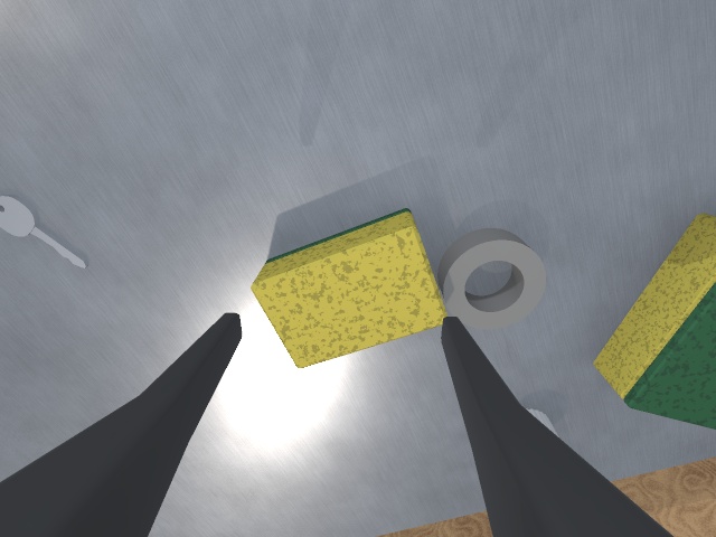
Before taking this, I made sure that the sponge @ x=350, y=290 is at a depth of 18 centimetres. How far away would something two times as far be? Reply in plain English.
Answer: That comes to 36 centimetres.
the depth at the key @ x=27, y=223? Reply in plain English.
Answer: 20.1 centimetres.
